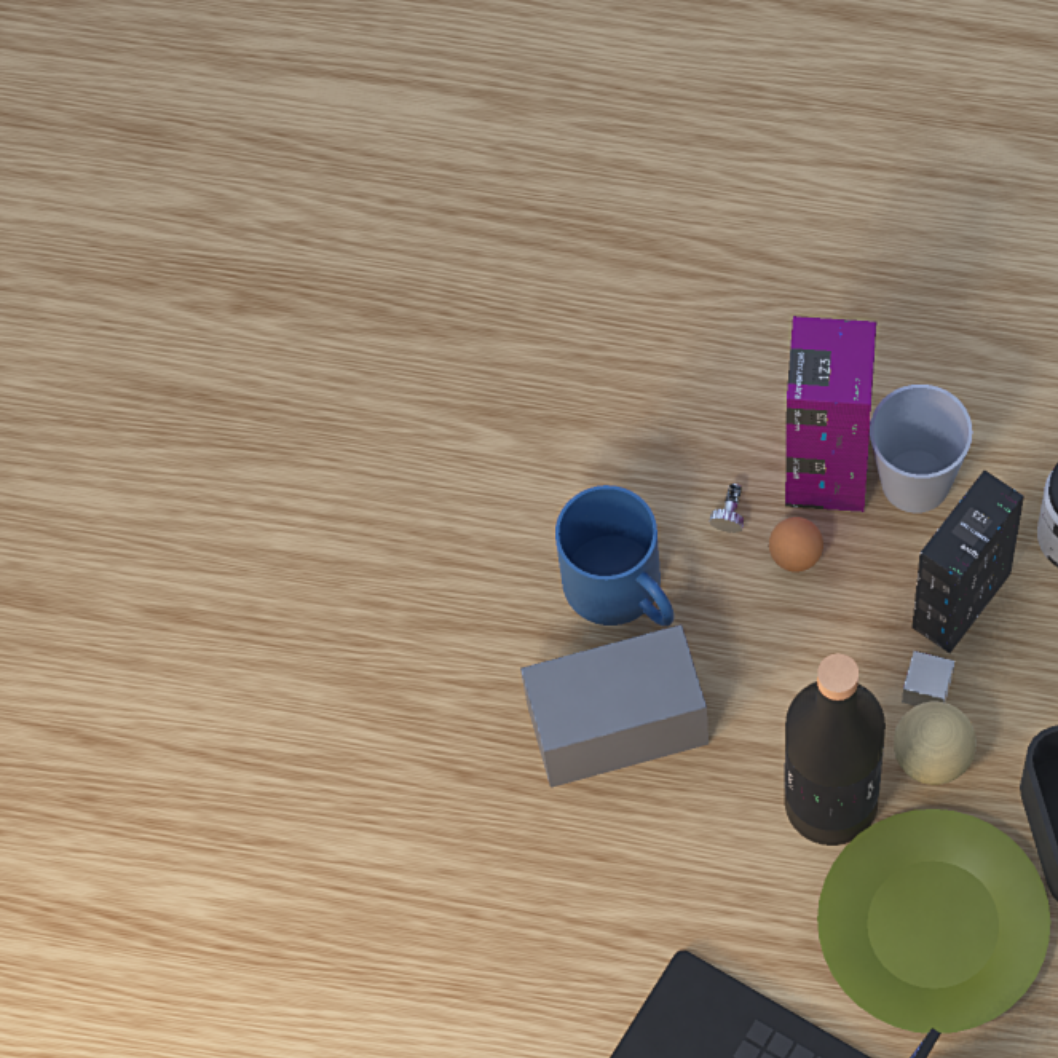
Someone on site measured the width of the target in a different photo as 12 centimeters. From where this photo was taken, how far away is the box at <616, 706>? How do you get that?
Real size ≈ 13.5 cm
Endpoints: (533, 728), (698, 683)
Size in pixels = √((698 − 533)² + (728 − 683)²) = 171 px
Focal length ≈ 3600 px
Depth = focal length × real size / size in pixels = 3600 × 13.5 / 171 = 284.2 cm
